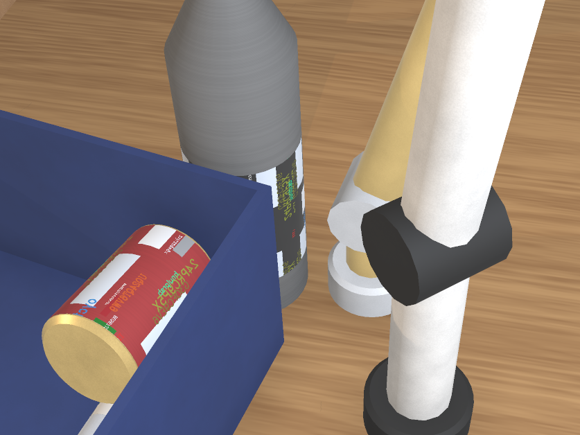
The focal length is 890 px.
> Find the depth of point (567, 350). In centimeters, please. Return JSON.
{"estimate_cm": 68.8}
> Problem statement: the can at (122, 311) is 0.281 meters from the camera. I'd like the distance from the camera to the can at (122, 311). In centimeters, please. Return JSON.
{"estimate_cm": 28.1}
